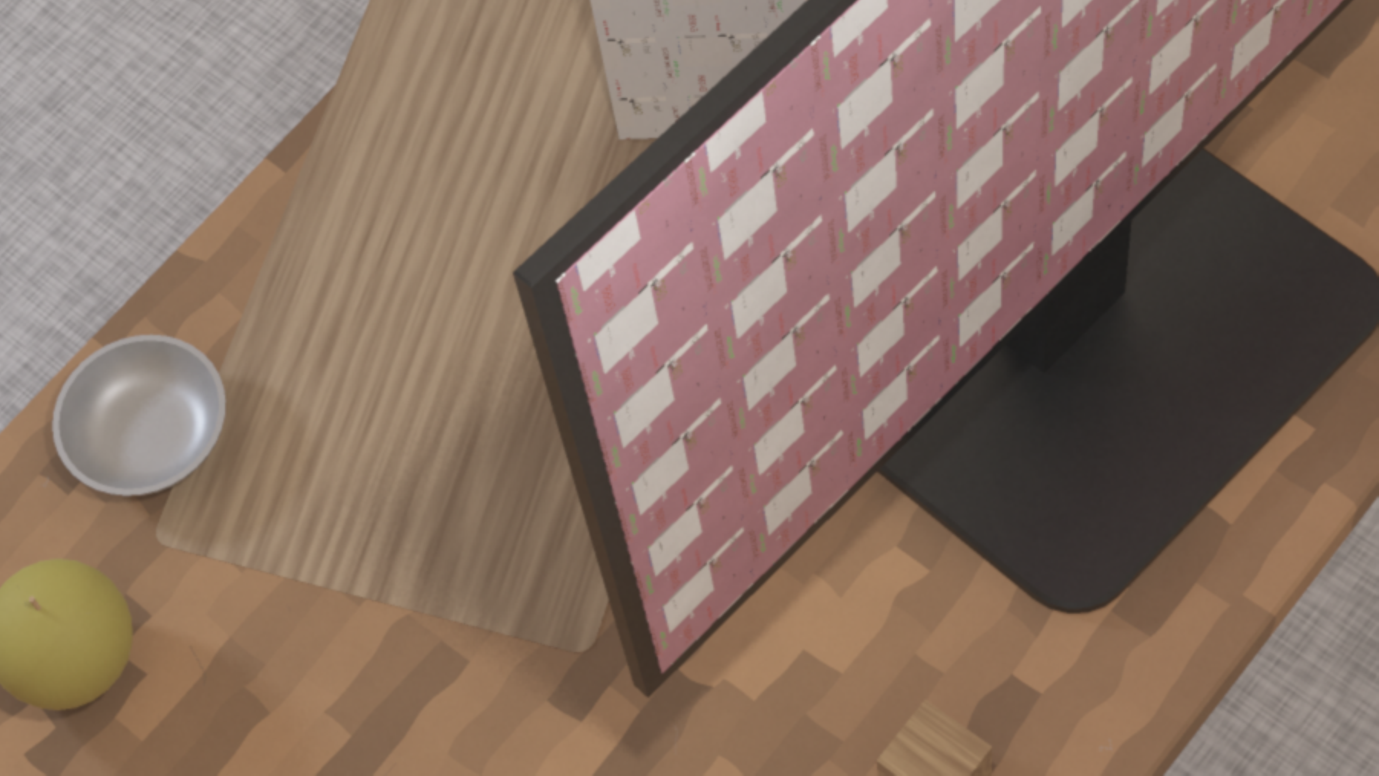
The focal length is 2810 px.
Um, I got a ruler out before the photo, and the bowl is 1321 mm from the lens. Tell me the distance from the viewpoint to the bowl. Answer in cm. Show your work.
Depth = 132.1 cm (as stated)
Answer: 132.1 cm
